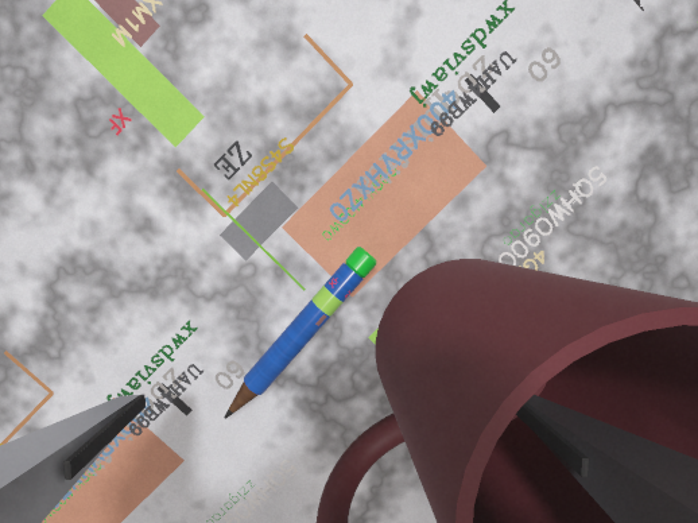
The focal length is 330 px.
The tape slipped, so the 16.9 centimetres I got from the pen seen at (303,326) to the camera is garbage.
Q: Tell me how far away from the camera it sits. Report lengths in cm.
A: 12.6 centimetres
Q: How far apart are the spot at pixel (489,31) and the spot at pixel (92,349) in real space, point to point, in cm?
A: 20.3 centimetres
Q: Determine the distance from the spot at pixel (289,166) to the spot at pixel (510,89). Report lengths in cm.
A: 9.1 centimetres
